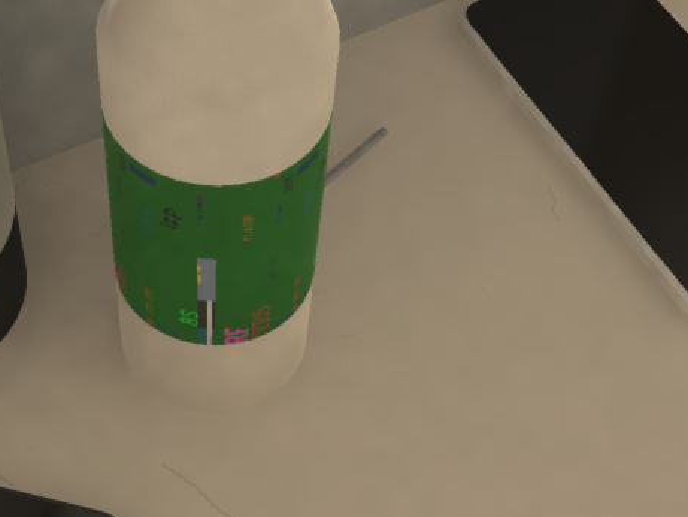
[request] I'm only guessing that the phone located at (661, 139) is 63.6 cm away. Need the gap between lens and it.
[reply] Around 51.8 cm
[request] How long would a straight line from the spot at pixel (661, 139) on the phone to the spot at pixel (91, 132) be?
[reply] Around 20.1 cm
